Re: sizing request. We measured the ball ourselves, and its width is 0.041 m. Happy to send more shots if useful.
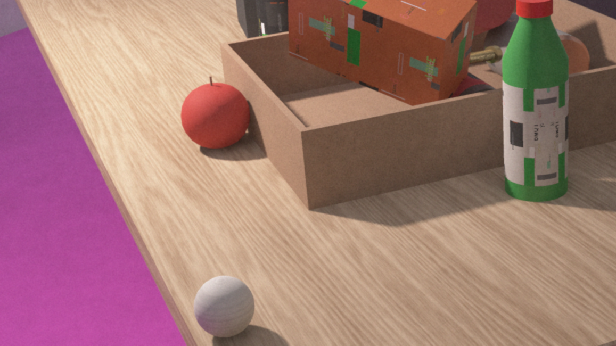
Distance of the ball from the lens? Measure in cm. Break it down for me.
Real size = 4.1 cm, as given
Edge pixels: (202, 328), (245, 284)
Size in the image = √((245 - 202)² + (328 - 284)²) = 62 px
Focal length ≈ 1030 px
Distance from the camera = focal length · real size / size in the image = 1030 · 4.1 / 62 = 68.1 cm
